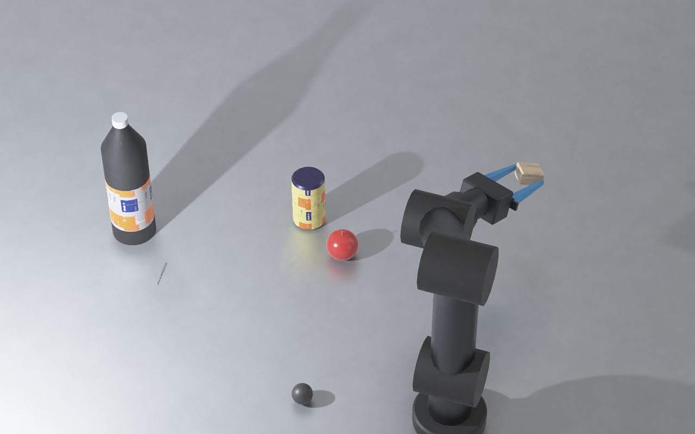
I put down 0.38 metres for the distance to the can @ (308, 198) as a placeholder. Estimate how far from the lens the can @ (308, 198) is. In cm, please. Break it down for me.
Actual size ≈ 13.2 cm
Edges: (307, 166), (309, 229)
Size in pixels = √((309 - 307)² + (229 - 166)²) = 63 px
Focal length ≈ 1890 px
Distance from the camera = focal length · actual size / size in pixels = 1890 · 13.2 / 63 = 396.0 cm
